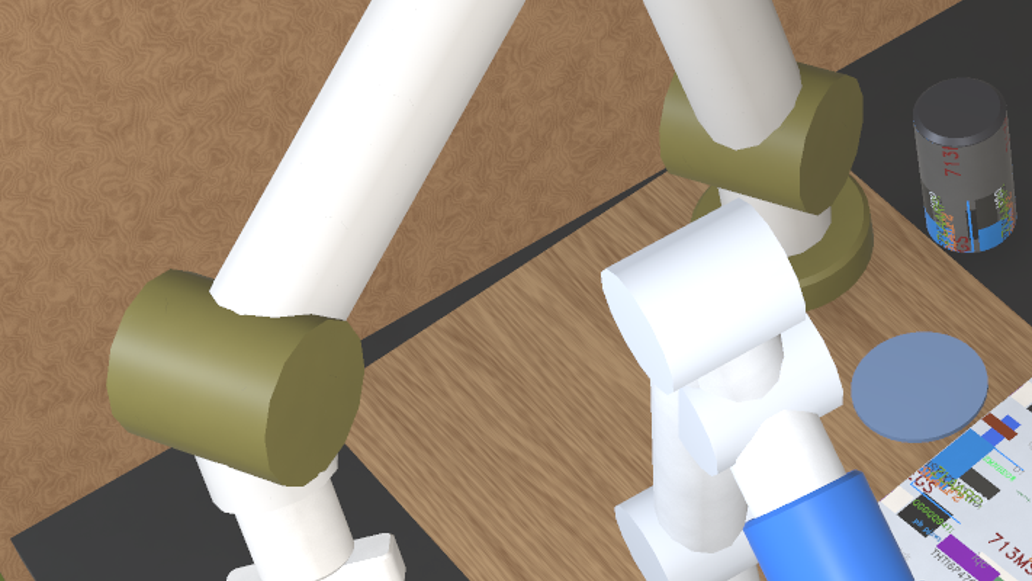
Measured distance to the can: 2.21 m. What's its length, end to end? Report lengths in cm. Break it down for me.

Depth ≈ 221.0 cm (your figure)
Edges: (956, 78), (973, 253)
Size in the image = √((973 - 956)² + (253 - 78)²) = 176 px
Focal length ≈ 3090 px
Physical size = depth × size in the image / focal length = 221.0 × 176 / 3090 = 12.6 cm
